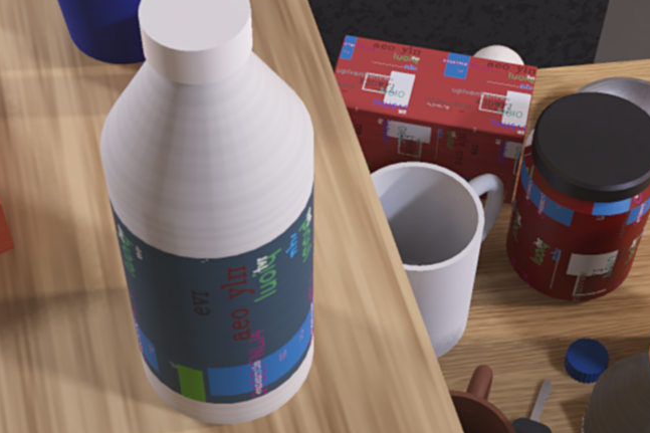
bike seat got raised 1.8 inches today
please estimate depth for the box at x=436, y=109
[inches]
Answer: 32.5 inches
